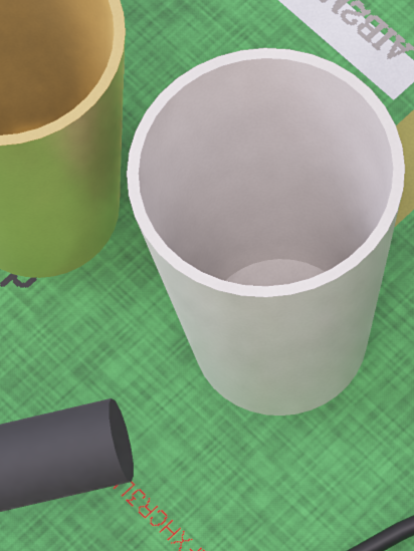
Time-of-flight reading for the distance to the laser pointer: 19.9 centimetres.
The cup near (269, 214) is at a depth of 96.9 centimetres.
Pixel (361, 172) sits 92.4 centimetres from the camera.
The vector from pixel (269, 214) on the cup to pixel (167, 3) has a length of 9.8 centimetres.
